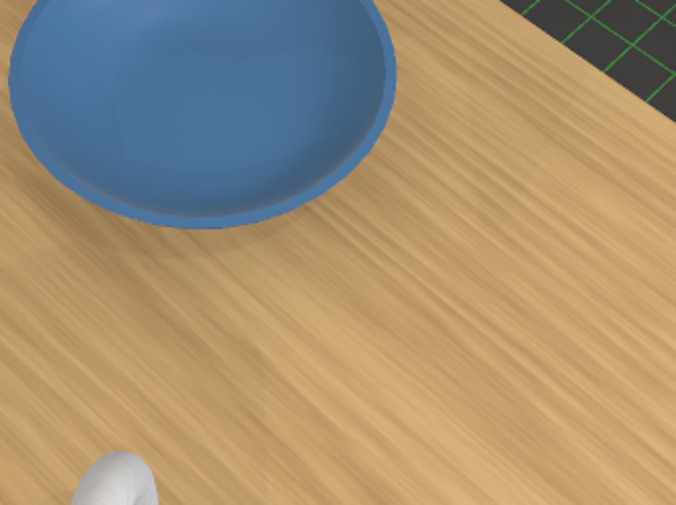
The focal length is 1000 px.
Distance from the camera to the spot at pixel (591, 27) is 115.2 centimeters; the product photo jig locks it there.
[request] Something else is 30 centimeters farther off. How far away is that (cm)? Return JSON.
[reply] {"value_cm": 145.2}
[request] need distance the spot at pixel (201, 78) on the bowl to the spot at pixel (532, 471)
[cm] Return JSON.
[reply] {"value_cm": 14.3}
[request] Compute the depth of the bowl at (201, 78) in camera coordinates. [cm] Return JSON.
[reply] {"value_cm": 29}
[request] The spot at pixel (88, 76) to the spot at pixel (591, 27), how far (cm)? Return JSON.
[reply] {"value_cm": 95.8}
